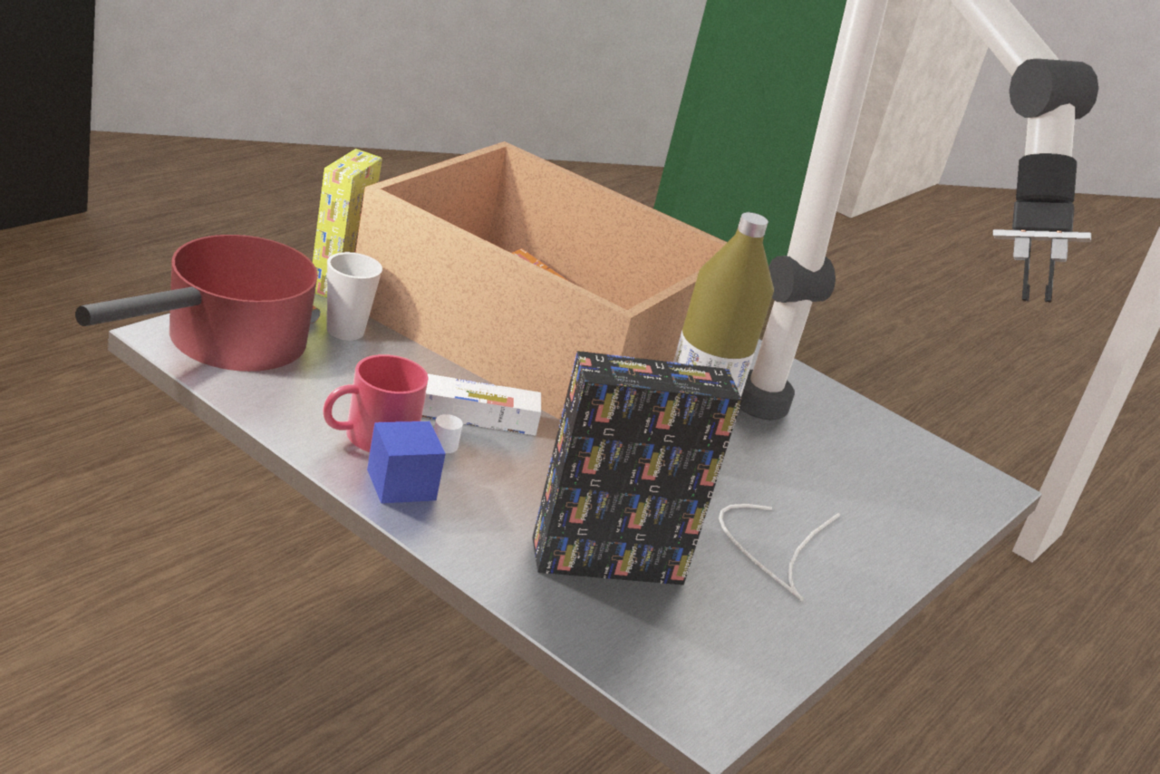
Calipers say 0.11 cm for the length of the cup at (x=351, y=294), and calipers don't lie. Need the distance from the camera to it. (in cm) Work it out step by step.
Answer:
0.11 cm can't be right, so I'll go by the picture.
True size: about 10.9 cm
Edge pixels: (354, 253), (354, 339)
Size in pixels = 339 - 253 = 86 px
Focal length: about 1420 px
Depth = focal length * true size / size in pixels = 1420 * 10.9 / 86 = 180.0 cm
